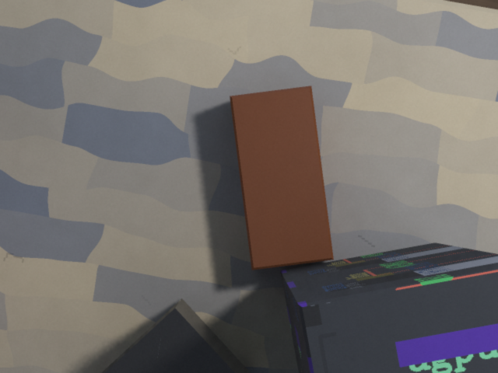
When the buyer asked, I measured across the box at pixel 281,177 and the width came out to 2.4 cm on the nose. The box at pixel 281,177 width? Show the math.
Real size ≈ 2.4 cm (given)
So the width is 2.4 cm.
